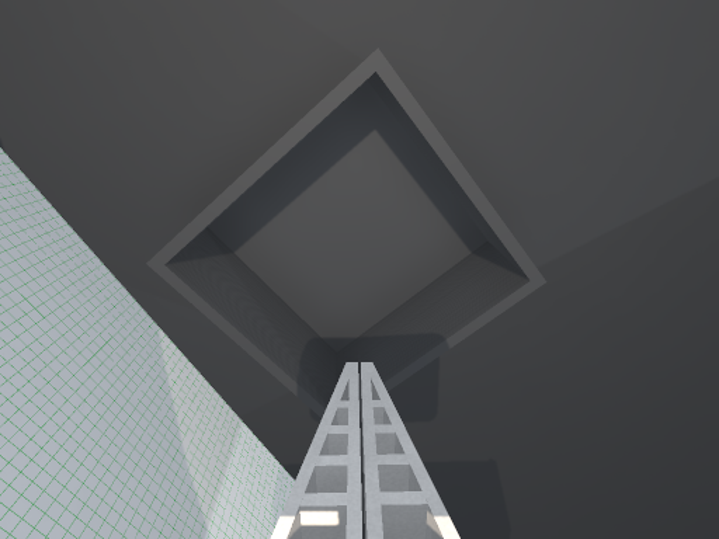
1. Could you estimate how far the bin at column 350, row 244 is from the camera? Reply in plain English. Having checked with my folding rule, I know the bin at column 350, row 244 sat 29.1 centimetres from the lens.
It's 29.1 centimetres away.
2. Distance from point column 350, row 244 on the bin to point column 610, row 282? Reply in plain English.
I get 20.3 centimetres.
